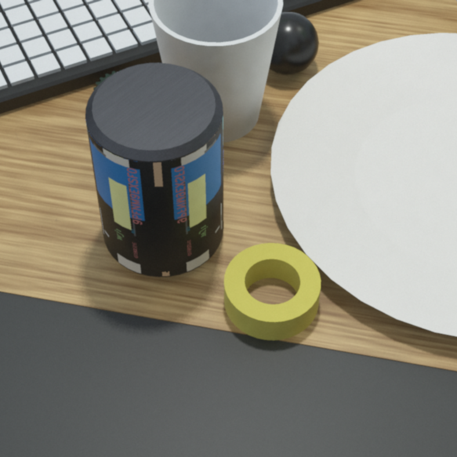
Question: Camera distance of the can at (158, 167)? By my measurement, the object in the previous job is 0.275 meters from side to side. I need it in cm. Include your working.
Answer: Physical size ~ 7.1 cm
Opposite edges: (93, 170), (222, 169)
Size in pixels = sqrt((222 - 93)**2 + (170 - 169)**2) = 129 px
Focal length ~ 1030 px
Depth = focal length * physical size / size in pixels = 1030 * 7.1 / 129 = 56.7 cm
